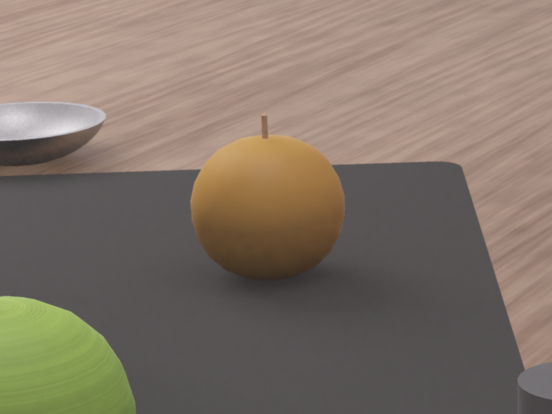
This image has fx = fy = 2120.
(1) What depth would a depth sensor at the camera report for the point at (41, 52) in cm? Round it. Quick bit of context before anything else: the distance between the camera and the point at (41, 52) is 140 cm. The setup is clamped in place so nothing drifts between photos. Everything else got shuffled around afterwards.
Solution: The camera is 140 cm from the point at (41, 52).
